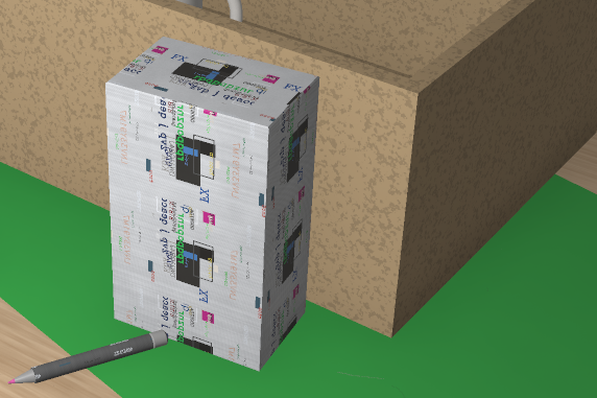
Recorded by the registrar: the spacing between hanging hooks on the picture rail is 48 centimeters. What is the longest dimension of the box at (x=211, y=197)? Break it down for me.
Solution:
Depth ≈ 79.8 cm
Opposite edges: (196, 348), (214, 49)
Size in pixels = √((214 − 196)² + (348 − 49)²) = 300 px
Focal length ≈ 1370 px
Real size = depth × size in pixels ÷ focal length = 79.8 × 300 ÷ 1370 = 17.5 cm
